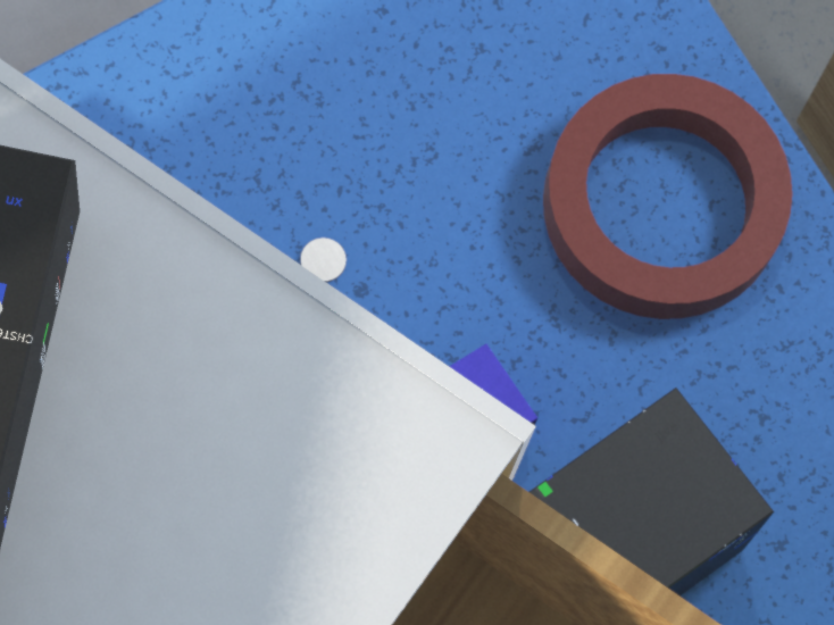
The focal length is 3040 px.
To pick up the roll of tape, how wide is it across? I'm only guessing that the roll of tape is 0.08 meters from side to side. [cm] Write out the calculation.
Distance ≈ 136.8 cm
Endpoints: (558, 142), (775, 250)
Span in the image = √((775 − 558)² + (250 − 142)²) = 242 px
True span = distance × span in the image ÷ focal length = 136.8 × 242 ÷ 3040 = 10.9 cm
